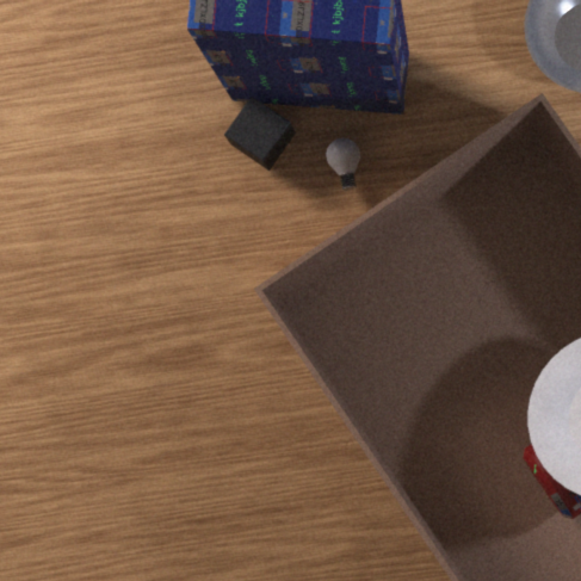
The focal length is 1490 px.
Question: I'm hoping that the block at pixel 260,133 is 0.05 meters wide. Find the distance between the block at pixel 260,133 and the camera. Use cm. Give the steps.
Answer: Physical size ≈ 5.2 cm
Edge pixels: (236, 116), (283, 149)
Apparent size = √((283 − 236)² + (149 − 116)²) = 57 px
Distance = focal length × physical size ÷ apparent size = 1490 × 5.2 ÷ 57 = 135.9 cm
